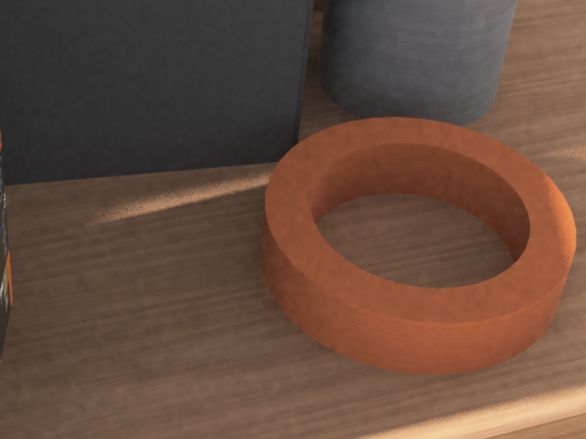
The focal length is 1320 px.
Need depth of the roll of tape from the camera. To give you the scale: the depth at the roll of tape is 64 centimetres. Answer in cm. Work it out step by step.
Depth = 64.0 cm (as stated)
No estimate is needed, so the answer is 64.0 cm.
